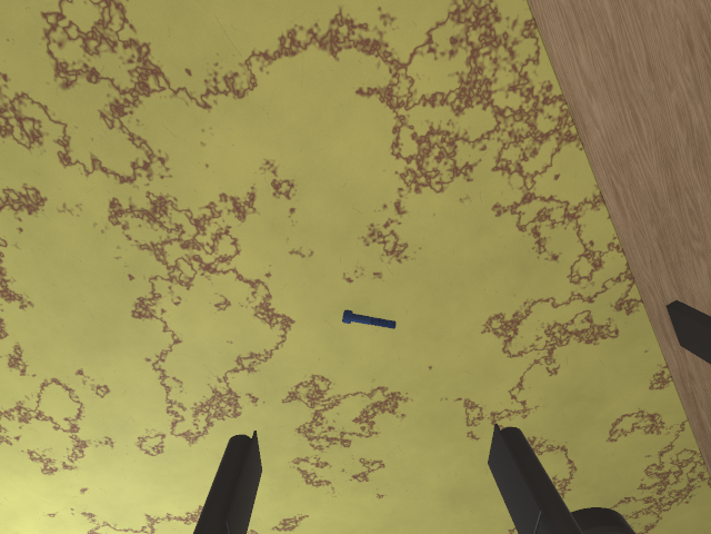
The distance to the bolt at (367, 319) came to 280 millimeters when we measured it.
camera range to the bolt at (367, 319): 280 millimeters
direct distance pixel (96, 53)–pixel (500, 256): 317 millimeters
